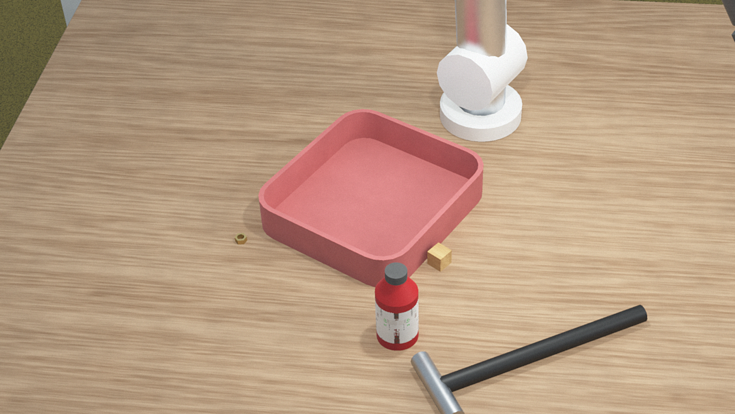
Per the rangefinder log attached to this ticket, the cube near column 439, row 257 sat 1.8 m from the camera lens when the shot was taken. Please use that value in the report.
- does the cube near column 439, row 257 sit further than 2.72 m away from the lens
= No
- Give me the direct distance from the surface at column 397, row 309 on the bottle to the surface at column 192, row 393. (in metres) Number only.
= 0.3
